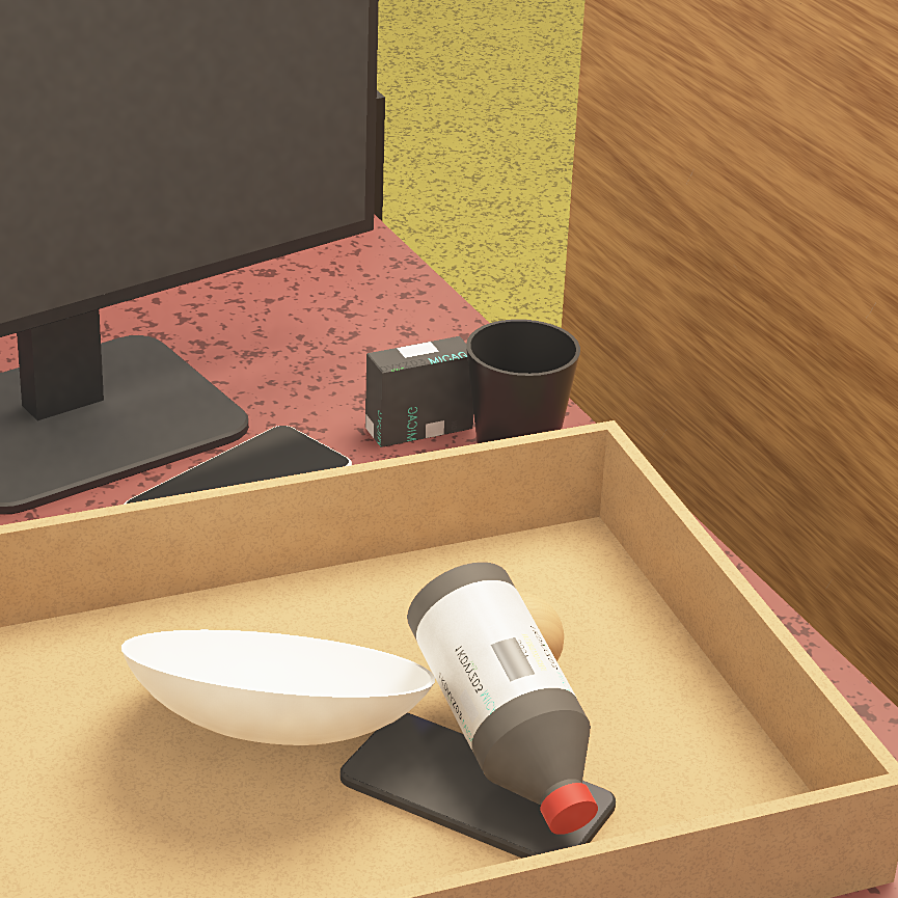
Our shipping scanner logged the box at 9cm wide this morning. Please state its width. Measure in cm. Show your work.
Physical size = 9.0 cm, as given
So the width is 9.0 cm.
